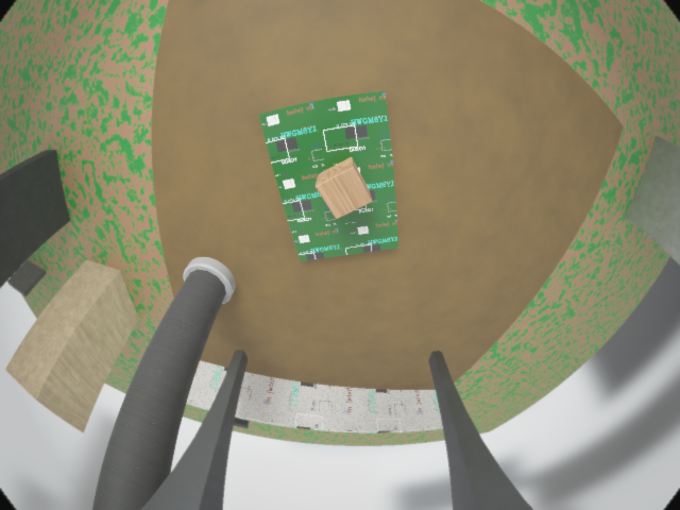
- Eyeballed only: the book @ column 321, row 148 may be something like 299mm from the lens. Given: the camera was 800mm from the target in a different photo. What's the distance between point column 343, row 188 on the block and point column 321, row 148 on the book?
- approx. 60mm
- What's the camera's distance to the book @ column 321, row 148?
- approx. 268mm
